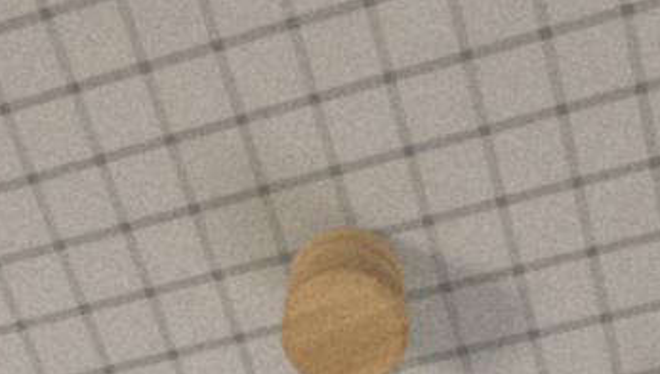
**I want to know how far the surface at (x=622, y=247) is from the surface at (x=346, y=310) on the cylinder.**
2.4 in

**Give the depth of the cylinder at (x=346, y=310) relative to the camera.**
6.2 in

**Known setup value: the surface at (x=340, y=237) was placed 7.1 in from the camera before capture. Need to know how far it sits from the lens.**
7.1 in

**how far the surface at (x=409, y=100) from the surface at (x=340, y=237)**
1.2 in

